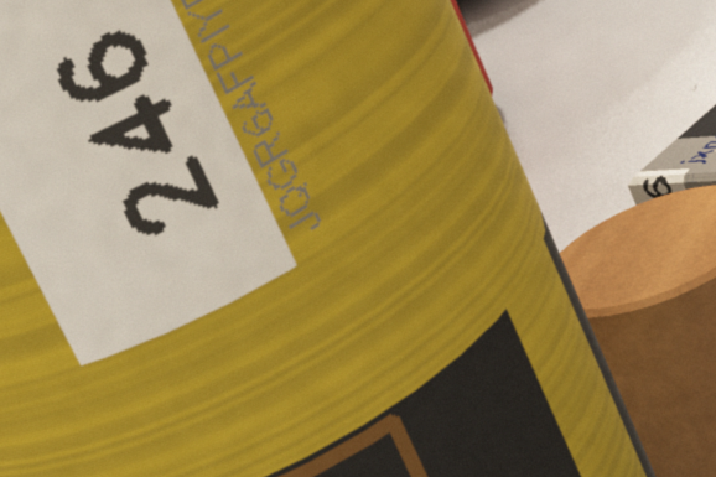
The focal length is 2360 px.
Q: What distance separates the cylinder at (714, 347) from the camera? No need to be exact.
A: 0.27 metres, roughly.
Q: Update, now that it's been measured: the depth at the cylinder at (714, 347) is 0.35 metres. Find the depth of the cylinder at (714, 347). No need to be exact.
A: Depth: 0.35 metres.
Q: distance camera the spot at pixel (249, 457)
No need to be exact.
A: The depth is 0.25 metres.
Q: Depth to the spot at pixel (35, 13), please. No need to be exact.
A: The depth is 0.23 metres.
